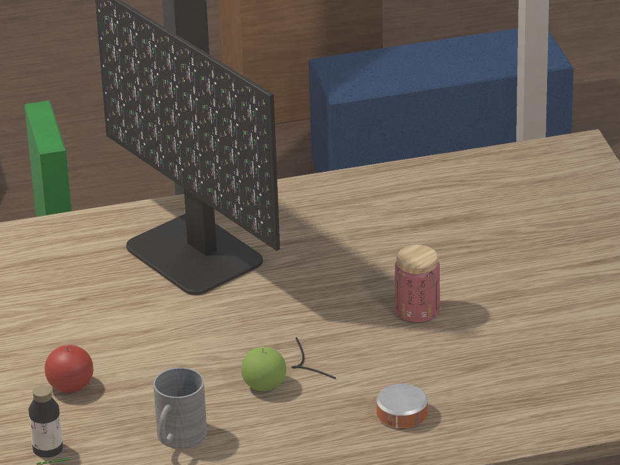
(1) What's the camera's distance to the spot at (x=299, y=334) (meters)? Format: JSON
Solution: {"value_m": 4.7}
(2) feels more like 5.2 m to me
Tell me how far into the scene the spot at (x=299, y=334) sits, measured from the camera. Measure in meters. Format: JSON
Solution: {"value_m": 4.7}
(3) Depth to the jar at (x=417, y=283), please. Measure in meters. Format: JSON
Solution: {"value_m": 4.67}
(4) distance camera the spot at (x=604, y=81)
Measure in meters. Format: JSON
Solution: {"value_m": 6.92}
